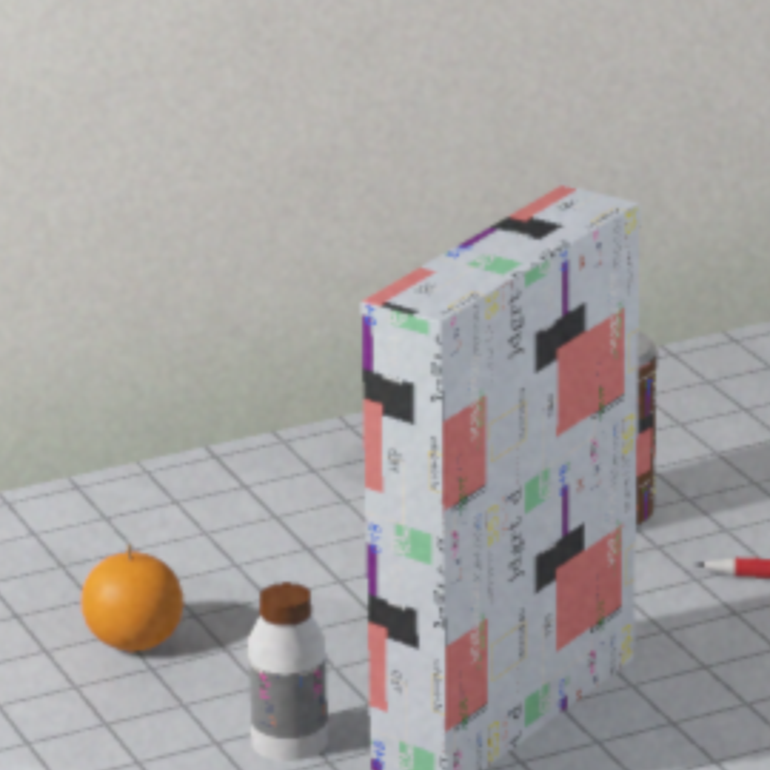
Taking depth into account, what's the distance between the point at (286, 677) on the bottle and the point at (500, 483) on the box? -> 0.17 m.
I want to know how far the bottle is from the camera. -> 2.31 m.
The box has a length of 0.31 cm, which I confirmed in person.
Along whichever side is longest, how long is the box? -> 0.31 cm can't be right. It looks like about 0.31 m.
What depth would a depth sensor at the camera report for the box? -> 2.25 m.
